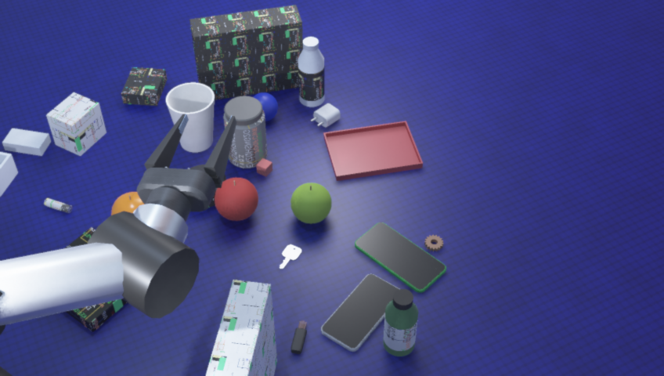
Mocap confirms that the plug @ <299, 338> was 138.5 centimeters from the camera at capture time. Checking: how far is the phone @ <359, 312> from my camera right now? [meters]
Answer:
1.422 m
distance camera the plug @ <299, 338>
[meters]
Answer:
1.385 m
